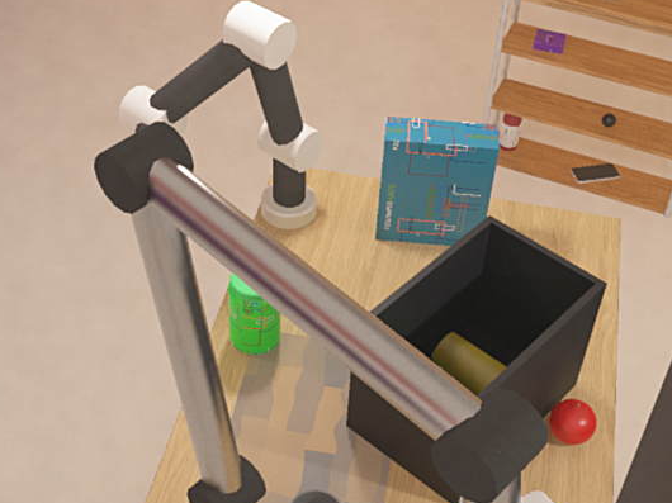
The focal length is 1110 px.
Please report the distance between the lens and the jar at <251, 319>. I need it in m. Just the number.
1.64
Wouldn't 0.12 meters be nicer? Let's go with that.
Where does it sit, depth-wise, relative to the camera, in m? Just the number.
1.64
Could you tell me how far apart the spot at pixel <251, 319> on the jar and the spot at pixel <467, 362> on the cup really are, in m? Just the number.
0.33
